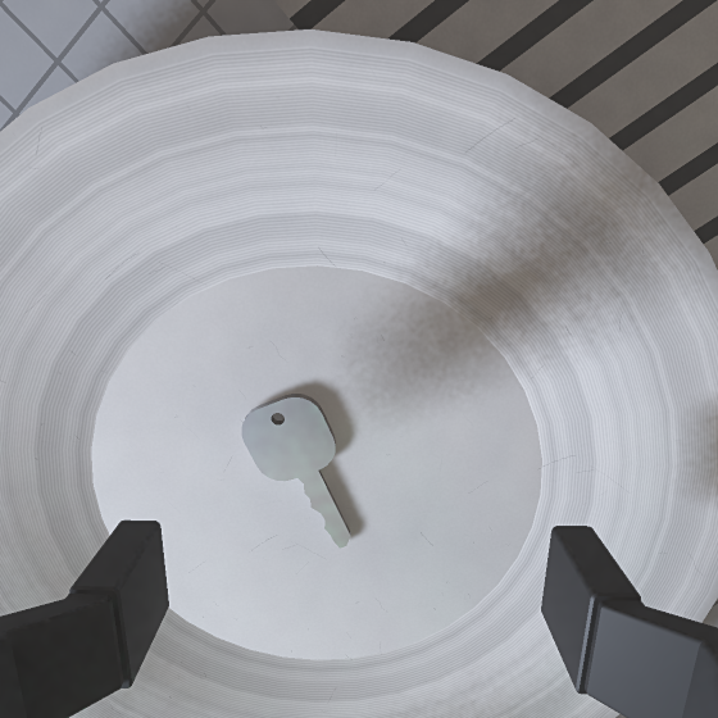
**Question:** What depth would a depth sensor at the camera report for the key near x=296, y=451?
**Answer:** 6.3in.

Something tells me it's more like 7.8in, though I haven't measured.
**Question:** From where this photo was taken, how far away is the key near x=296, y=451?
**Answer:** 6.3in.

